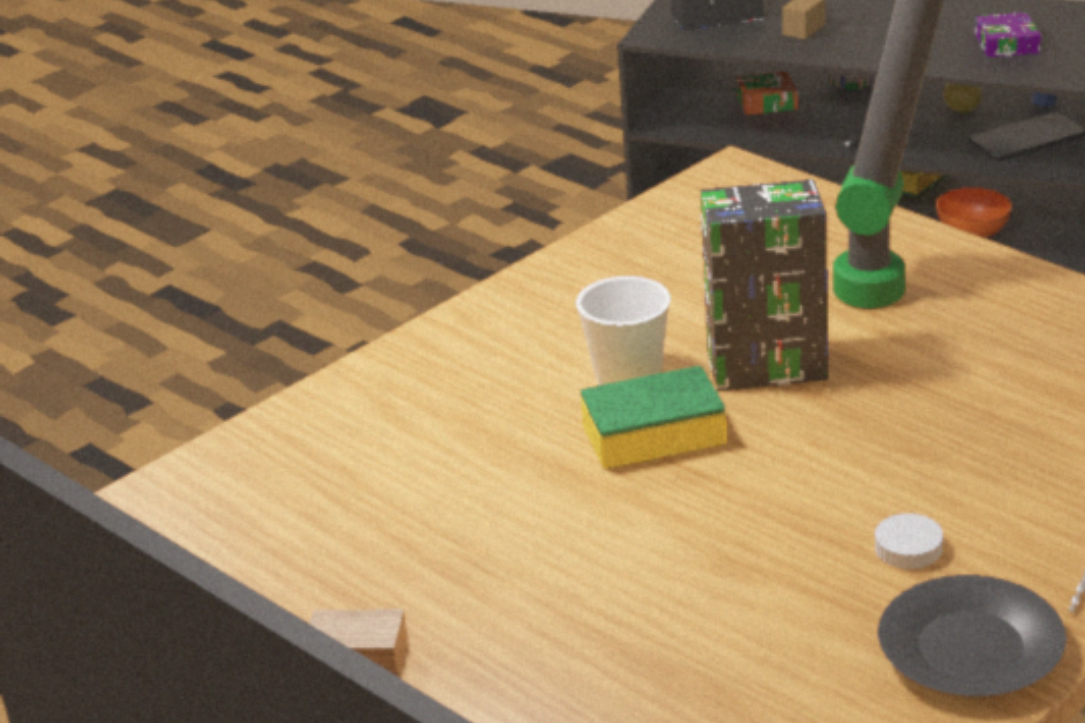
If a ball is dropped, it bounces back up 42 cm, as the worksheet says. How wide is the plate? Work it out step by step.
Depth ≈ 157.3 cm
Edges: (878, 635), (1065, 635)
Size in the image = 1065 - 878 = 187 px
Focal length ≈ 2110 px
Actual size = depth × size in the image / focal length = 157.3 × 187 / 2110 = 13.9 cm
